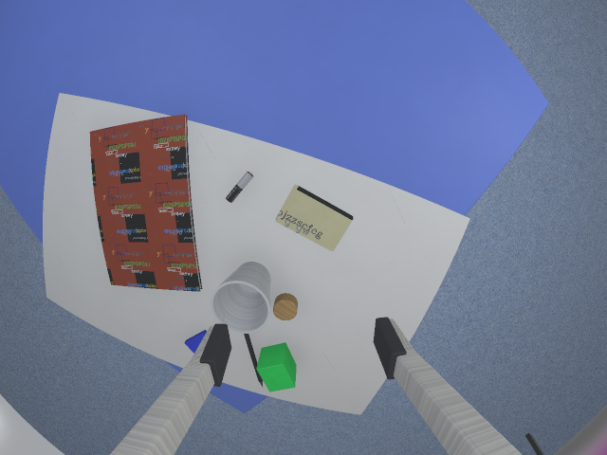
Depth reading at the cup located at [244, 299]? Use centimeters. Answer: approximately 37.3 centimeters
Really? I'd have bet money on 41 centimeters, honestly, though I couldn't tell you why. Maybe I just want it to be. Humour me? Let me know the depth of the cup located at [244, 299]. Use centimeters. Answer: approximately 37.3 centimeters
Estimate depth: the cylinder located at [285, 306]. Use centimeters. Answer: approximately 37.3 centimeters
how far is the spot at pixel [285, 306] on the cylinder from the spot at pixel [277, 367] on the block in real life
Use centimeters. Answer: approximately 8.9 centimeters
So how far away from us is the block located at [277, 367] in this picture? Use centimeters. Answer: approximately 36.6 centimeters
